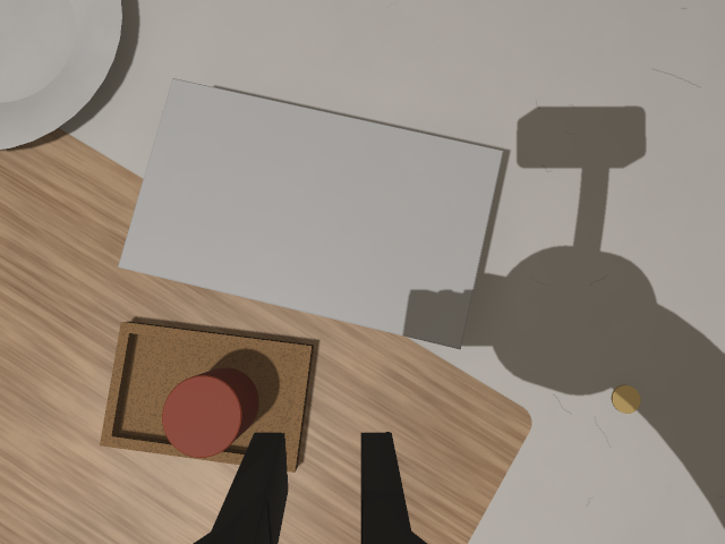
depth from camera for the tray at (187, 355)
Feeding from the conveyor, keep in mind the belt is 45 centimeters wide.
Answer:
The depth is 29.7 centimeters.
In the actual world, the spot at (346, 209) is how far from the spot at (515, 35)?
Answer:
Somewhere around 18.2 centimeters.
